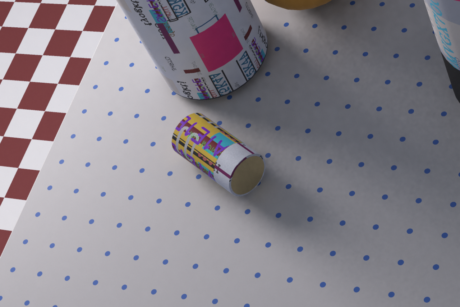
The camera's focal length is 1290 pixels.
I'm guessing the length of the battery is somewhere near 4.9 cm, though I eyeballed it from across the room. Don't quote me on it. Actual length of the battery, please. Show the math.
Distance ≈ 70.3 cm
Edges: (178, 124), (258, 183)
Size in pixels = √((258 − 178)² + (183 − 124)²) = 99 px
Actual size = distance × size in pixels / focal length = 70.3 × 99 / 1290 = 5.4 cm
